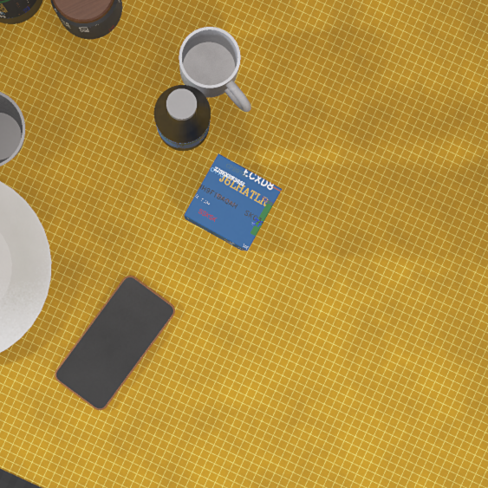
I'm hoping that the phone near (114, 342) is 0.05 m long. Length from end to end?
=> About 0.15 m, I think.
